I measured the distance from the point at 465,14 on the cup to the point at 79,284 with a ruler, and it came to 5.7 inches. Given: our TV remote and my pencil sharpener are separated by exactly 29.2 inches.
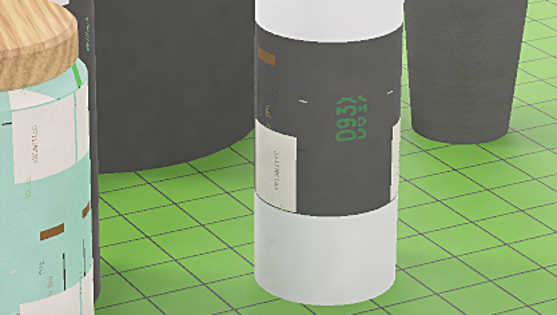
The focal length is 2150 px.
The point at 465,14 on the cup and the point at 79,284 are 5.7 inches apart.
